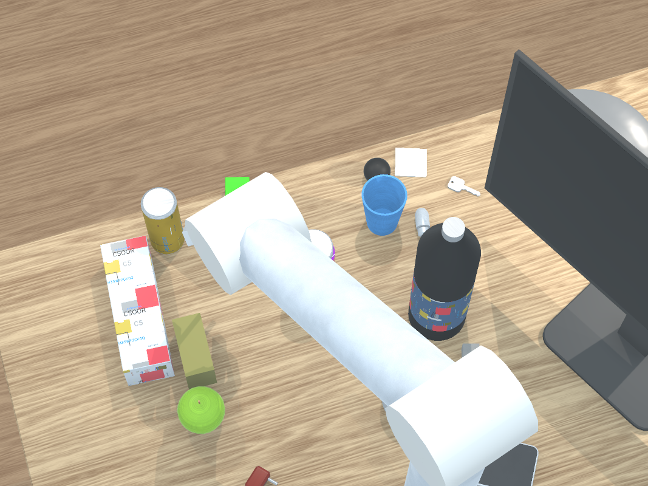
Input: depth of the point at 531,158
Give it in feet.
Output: ~6.4 feet
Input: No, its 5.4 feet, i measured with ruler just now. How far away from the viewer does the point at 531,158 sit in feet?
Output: 5.4 feet
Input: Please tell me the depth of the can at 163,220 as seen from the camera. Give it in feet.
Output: ~5.8 feet
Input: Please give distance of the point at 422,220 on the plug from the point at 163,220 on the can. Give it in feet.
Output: ~1.1 feet
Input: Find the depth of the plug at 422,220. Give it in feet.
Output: ~6.1 feet
